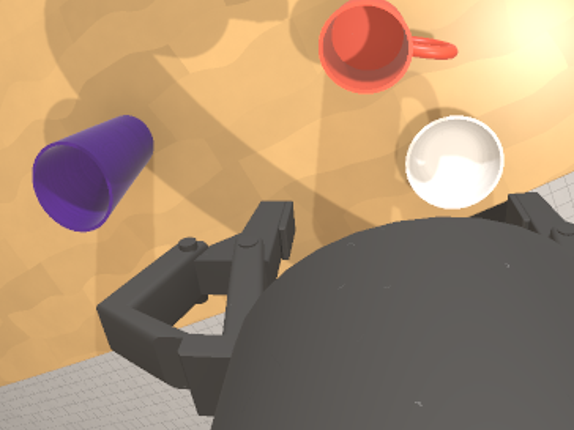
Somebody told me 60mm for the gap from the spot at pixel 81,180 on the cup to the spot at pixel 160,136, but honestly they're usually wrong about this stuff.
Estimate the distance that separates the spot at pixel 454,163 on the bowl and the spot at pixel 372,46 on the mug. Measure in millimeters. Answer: 127mm
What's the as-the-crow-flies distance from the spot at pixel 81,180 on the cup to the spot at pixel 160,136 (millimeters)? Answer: 86mm
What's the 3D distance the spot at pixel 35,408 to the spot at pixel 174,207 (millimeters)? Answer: 1710mm
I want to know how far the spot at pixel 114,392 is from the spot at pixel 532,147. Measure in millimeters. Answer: 1586mm
